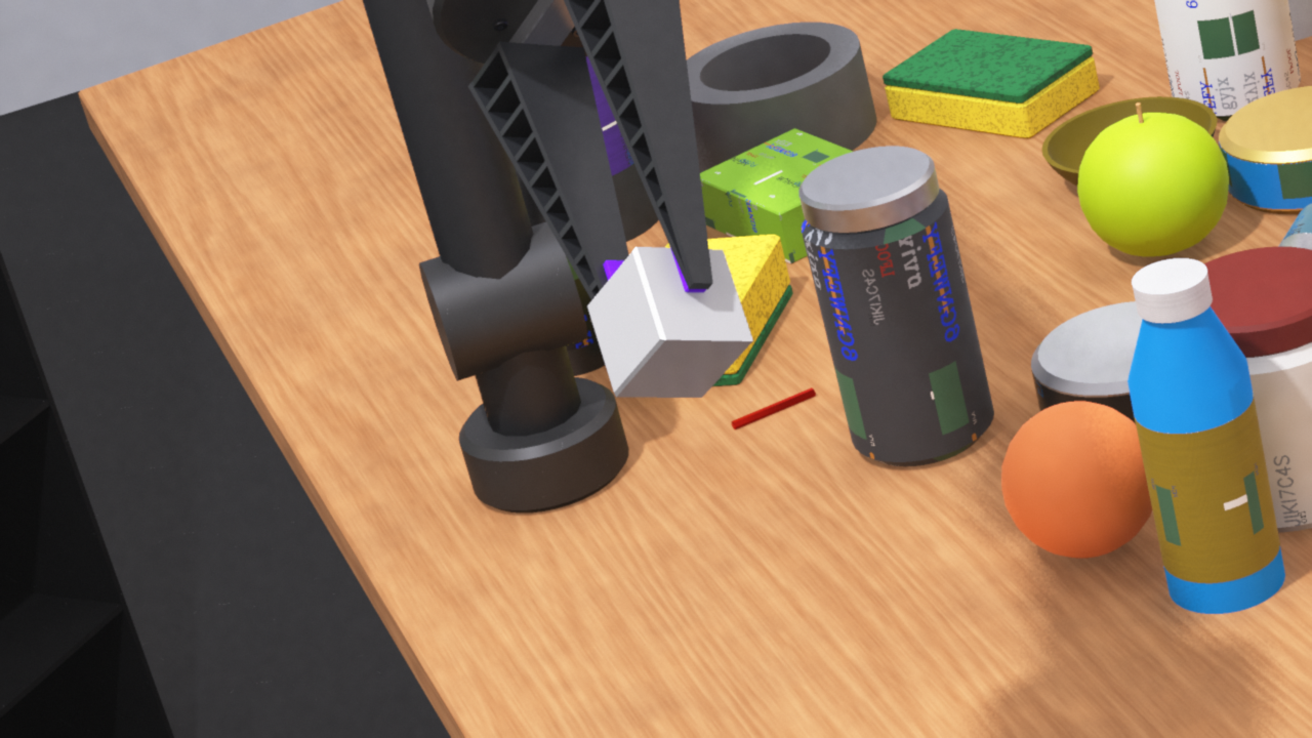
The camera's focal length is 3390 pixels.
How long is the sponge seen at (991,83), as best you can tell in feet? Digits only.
0.4
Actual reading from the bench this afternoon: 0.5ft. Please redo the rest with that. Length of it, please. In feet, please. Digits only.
0.5
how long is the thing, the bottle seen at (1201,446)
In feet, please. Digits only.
0.6
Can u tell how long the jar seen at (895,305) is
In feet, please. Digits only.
0.6
